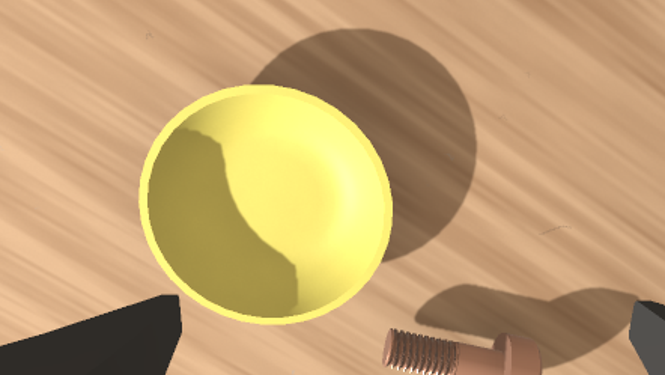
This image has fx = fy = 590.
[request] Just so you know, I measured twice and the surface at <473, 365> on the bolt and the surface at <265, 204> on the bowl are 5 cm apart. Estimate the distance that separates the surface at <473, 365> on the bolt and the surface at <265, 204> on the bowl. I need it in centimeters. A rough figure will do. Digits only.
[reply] 5
